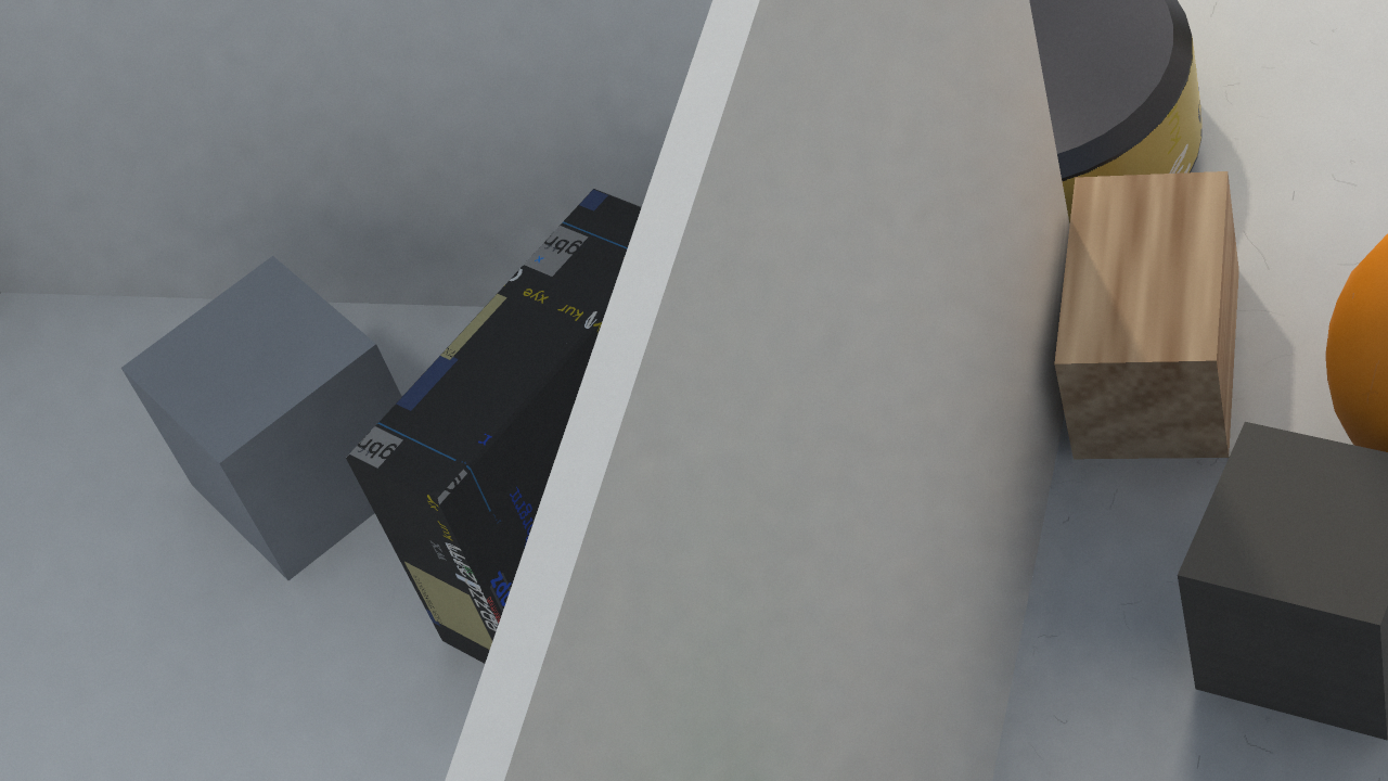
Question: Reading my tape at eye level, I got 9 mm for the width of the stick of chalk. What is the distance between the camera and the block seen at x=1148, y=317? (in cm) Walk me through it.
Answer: Actual size ≈ 6.5 cm
Edge pixels: (1139, 458), (1154, 174)
Size in the image = √((1154 − 1139)² + (458 − 174)²) = 284 px
Focal length ≈ 2610 px
Depth = focal length × actual size / size in the image = 2610 × 6.5 / 284 = 59.7 cm
